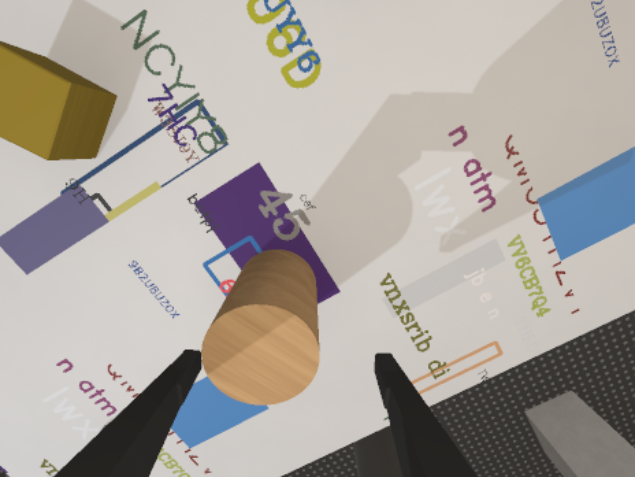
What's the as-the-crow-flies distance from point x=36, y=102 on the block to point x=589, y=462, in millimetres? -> About 1755 millimeters.
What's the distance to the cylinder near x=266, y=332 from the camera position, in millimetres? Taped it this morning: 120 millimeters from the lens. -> The depth is 120 millimeters.
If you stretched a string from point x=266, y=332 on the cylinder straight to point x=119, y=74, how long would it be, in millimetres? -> 148 millimeters
